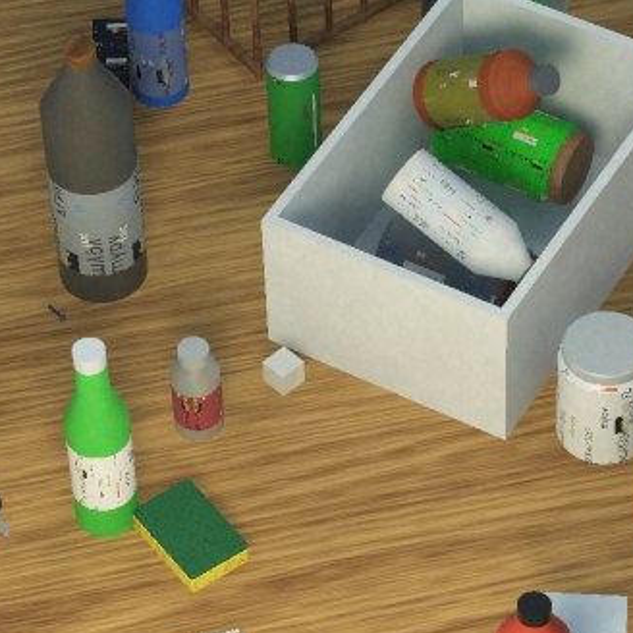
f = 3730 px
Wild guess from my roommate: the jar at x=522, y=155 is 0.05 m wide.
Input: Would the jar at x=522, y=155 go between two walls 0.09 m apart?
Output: Yes
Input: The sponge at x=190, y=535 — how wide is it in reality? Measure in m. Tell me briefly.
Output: The sponge at x=190, y=535 measures 0.07 m across.
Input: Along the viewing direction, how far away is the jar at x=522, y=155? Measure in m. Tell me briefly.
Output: In camera coordinates, the jar at x=522, y=155 has a depth of 3.67 m.
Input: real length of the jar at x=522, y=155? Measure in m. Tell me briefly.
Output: The span of the jar at x=522, y=155 along its longest direction is 0.13 m.
